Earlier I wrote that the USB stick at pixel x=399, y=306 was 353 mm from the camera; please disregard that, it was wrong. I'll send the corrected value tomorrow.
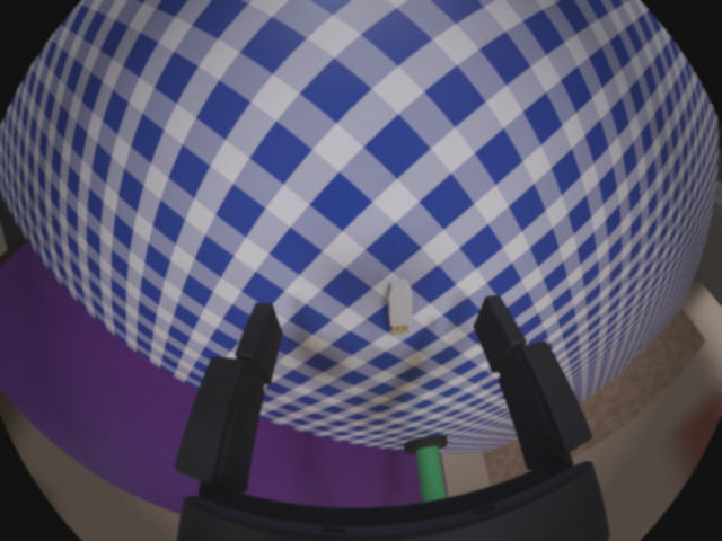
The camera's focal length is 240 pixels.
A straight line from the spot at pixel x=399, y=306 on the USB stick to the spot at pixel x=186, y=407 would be 518 mm long.
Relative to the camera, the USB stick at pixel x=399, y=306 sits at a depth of 149 mm.
